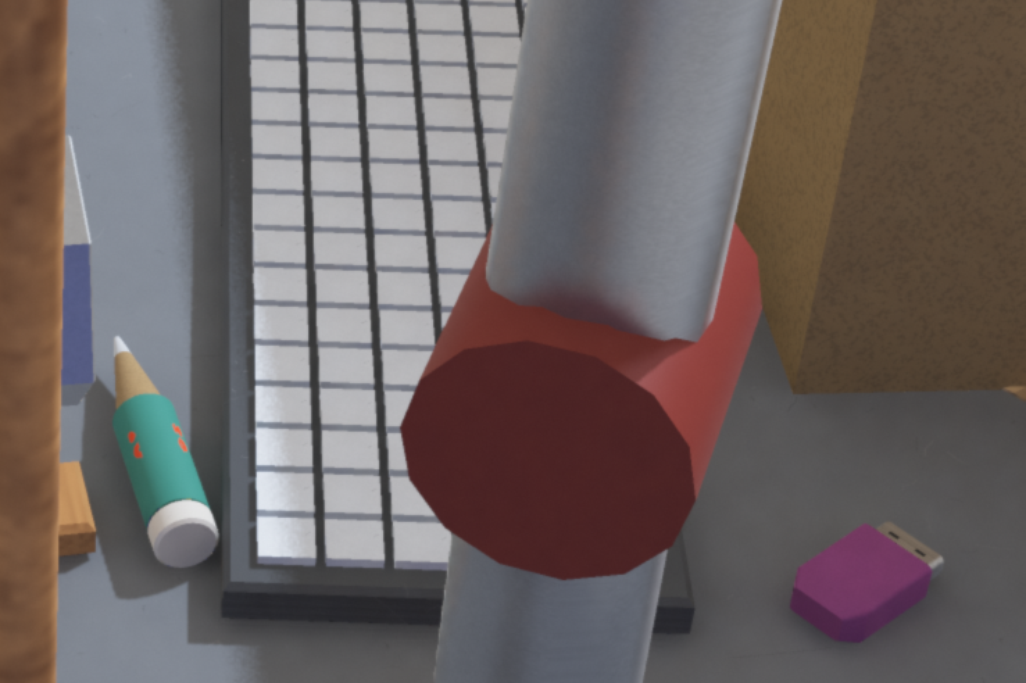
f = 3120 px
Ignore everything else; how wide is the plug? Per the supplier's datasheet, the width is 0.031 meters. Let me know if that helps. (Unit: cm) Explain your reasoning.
Physical size = 3.1 cm (as stated)
Answer: 3.1 cm
